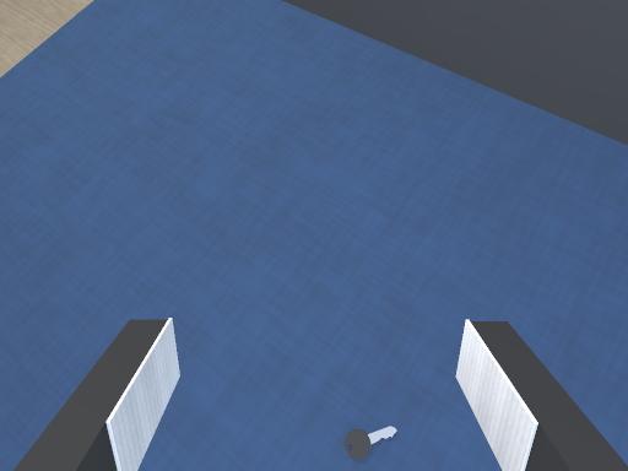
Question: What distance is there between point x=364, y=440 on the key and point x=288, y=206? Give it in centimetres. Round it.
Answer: approximately 21 cm

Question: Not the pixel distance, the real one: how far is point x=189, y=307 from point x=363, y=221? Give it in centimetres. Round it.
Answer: approximately 18 cm

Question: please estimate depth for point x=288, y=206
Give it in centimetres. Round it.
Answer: approximately 39 cm

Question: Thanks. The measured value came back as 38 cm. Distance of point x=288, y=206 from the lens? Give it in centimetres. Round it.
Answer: 38 cm

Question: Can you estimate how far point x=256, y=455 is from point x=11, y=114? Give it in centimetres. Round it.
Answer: approximately 47 cm

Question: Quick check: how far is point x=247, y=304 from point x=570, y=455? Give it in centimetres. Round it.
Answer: approximately 29 cm

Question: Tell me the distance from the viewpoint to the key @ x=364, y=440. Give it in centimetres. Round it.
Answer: approximately 29 cm

